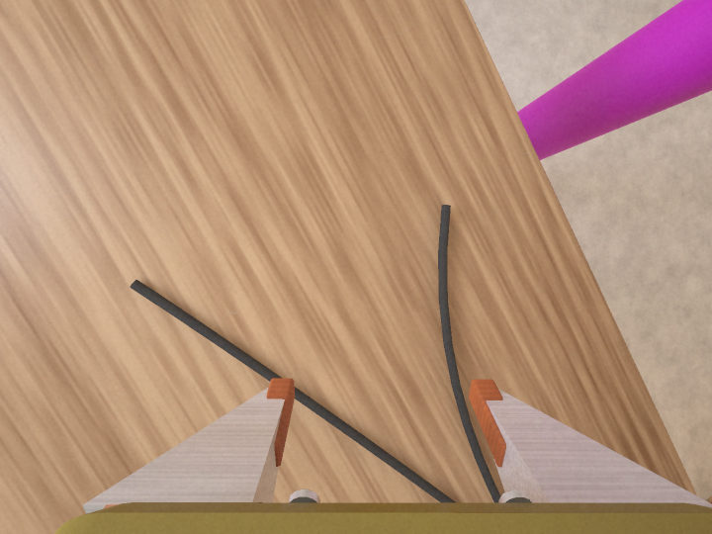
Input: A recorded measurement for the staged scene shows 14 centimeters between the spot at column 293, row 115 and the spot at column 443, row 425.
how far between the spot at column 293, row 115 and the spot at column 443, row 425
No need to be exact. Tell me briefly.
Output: I get 14 centimeters.
